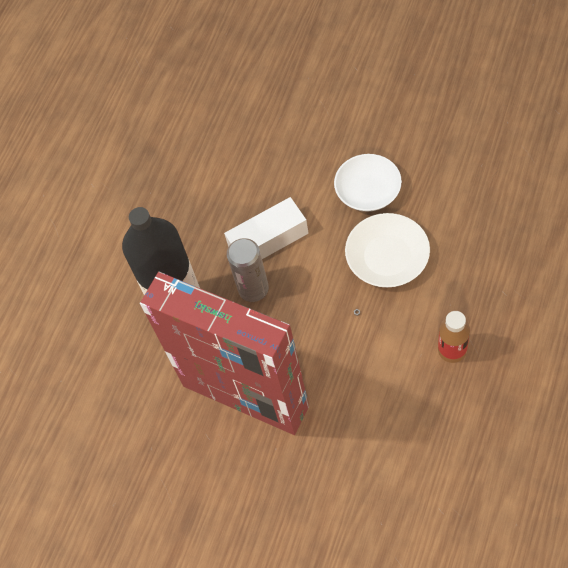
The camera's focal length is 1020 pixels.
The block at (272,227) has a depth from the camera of 1.7 m.
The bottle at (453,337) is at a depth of 1.6 m.
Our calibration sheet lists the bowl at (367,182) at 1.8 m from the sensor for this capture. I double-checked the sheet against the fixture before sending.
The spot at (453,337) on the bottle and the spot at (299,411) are 0.3 m apart.
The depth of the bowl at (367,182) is 1.8 m.
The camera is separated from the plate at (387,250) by 1.7 m.
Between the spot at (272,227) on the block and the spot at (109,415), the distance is 0.4 m.
